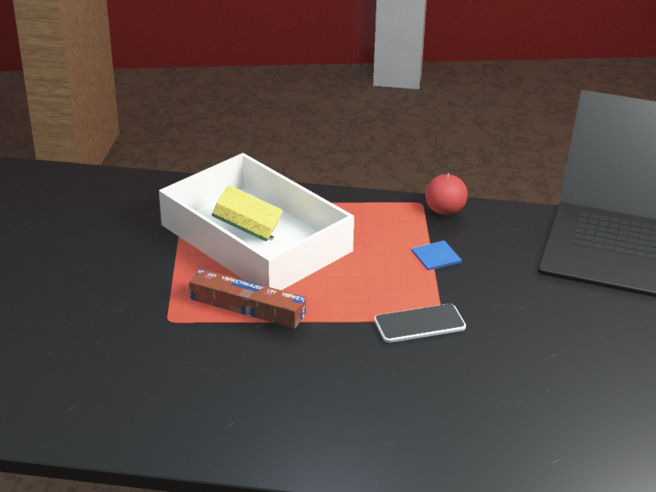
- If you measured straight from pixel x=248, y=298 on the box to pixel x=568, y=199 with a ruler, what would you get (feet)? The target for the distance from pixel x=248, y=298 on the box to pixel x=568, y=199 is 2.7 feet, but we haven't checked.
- Looks like 2.2 feet.
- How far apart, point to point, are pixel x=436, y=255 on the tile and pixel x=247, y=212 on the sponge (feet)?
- Straight line: 1.1 feet.
